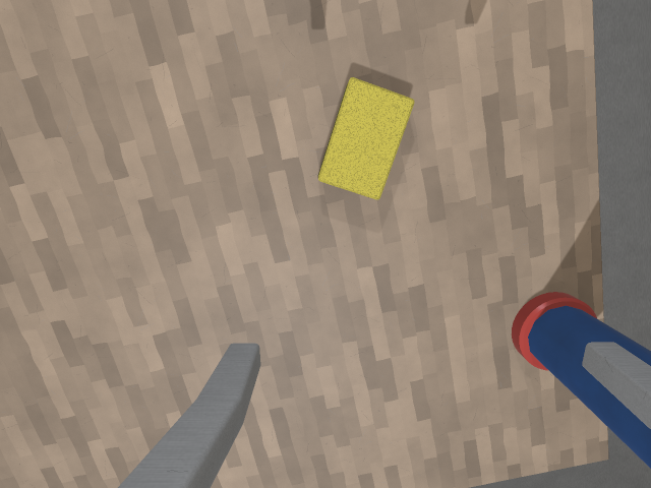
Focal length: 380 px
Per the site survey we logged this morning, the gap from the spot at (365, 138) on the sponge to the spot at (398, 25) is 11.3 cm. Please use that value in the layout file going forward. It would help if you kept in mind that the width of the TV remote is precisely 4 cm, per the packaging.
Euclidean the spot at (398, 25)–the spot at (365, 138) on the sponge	11.3 cm
